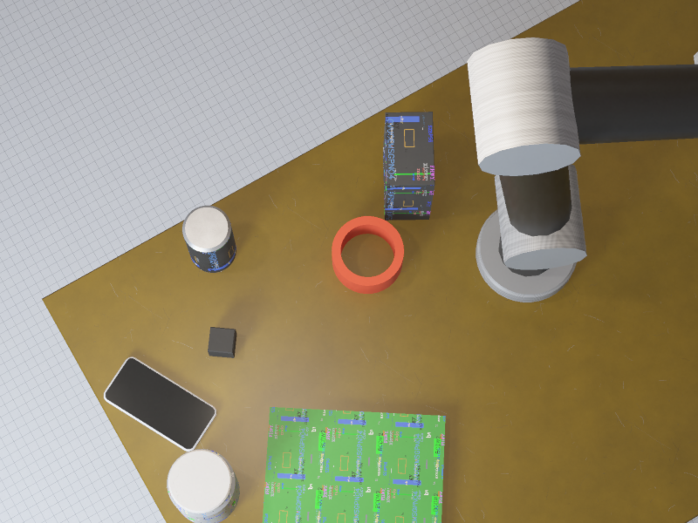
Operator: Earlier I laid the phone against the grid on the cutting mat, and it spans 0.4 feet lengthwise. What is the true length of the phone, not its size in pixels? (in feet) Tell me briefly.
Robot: The span of the phone along its longest direction is 0.4 feet.
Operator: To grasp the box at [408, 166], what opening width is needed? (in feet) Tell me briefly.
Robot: For the box at [408, 166], the width is 0.2 feet.
